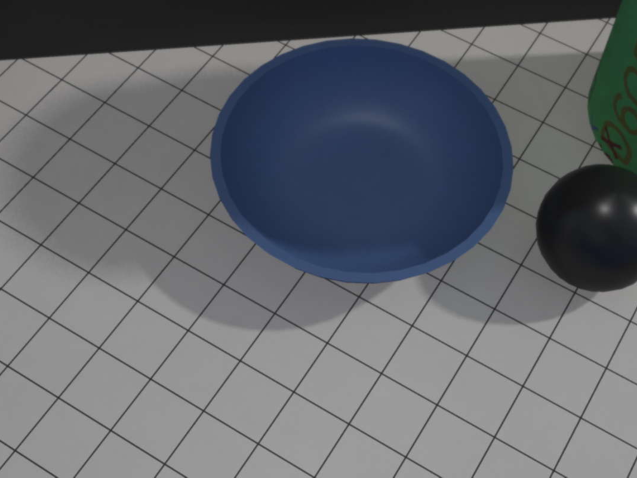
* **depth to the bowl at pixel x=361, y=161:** 0.325 m
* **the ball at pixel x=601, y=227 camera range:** 0.279 m
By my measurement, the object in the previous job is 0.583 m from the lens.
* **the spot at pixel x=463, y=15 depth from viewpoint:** 0.356 m
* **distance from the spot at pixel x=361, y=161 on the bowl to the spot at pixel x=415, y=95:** 0.027 m
